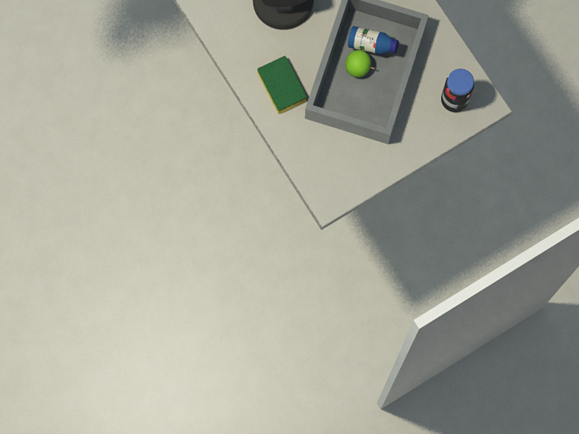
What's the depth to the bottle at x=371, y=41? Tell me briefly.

Roughly 3.66 meters from the viewpoint.

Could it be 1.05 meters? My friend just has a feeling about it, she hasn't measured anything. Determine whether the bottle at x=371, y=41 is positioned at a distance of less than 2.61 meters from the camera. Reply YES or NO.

NO

